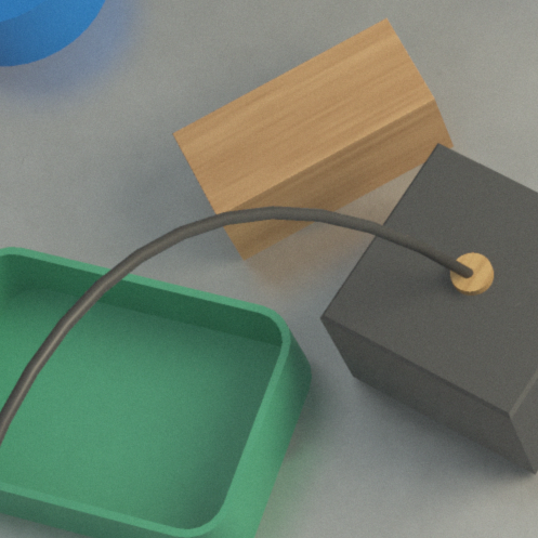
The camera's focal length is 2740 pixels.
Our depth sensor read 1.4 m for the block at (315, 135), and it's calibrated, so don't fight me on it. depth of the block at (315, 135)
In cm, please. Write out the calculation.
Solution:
Depth ≈ 140.0 cm (as stated)
So the depth is 140.0 cm.
